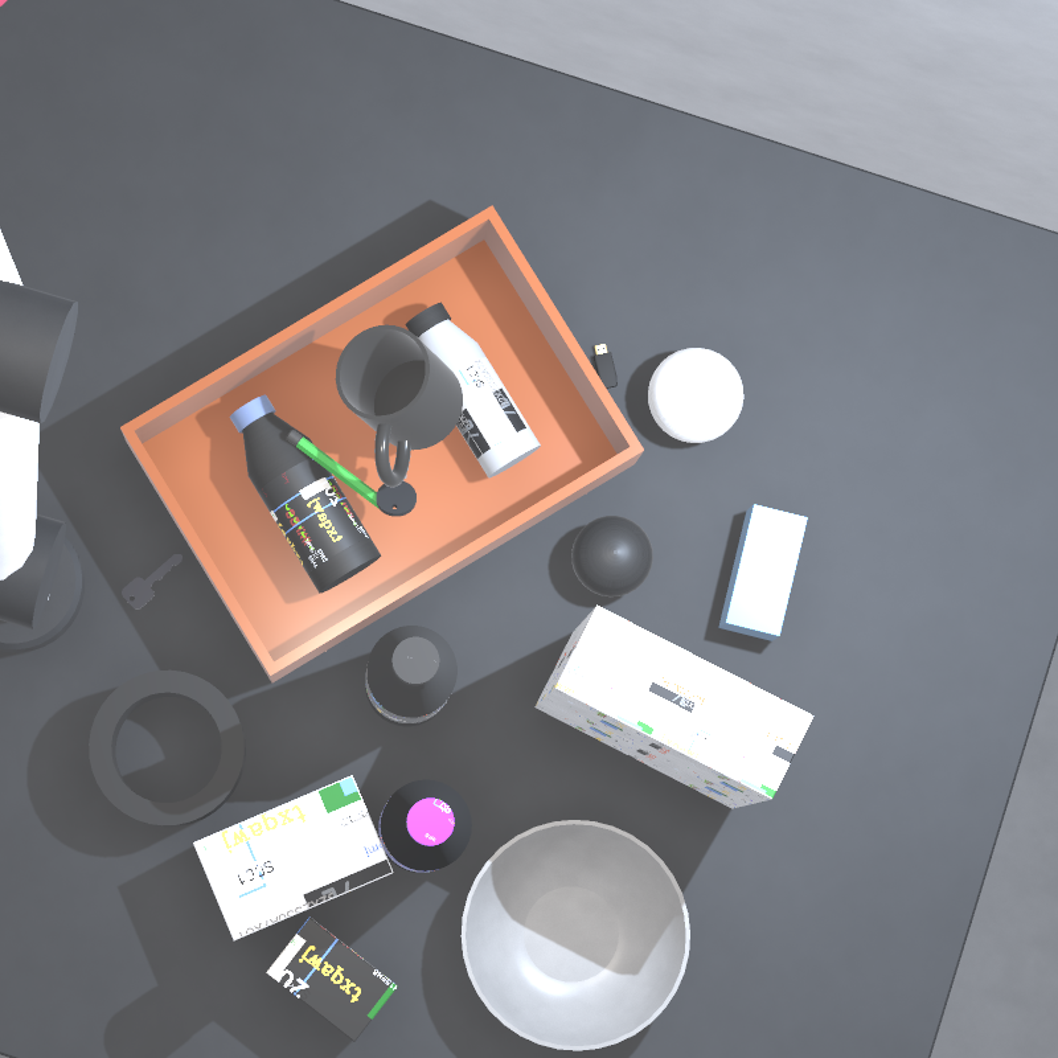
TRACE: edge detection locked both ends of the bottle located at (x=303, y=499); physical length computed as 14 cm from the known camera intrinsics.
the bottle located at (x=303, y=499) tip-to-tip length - 14 cm.
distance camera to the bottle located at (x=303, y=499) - 227 cm.
